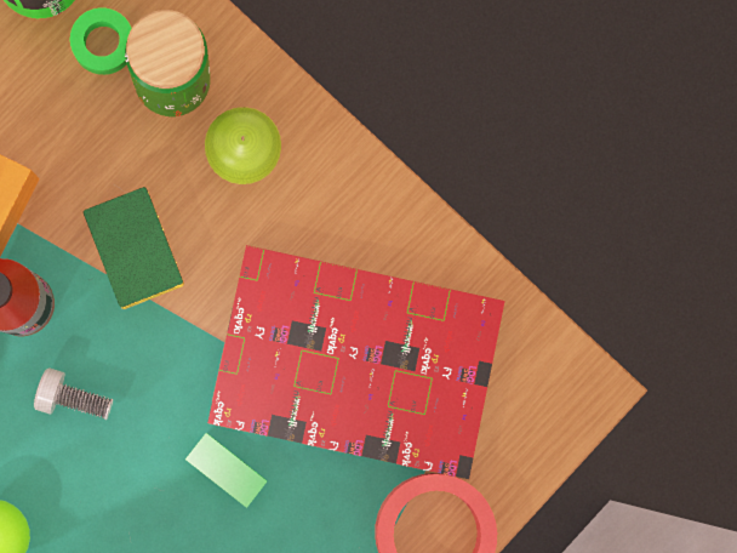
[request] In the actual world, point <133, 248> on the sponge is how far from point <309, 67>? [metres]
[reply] It's about 1 m.
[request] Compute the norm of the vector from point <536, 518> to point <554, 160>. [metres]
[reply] Estimated: 0.53 m.
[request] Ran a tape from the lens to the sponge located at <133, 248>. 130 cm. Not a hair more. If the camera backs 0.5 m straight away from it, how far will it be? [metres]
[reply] It works out to 1.8 m.
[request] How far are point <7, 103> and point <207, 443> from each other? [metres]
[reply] It comes to 0.34 m.
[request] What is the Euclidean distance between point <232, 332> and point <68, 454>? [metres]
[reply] I get 0.17 m.
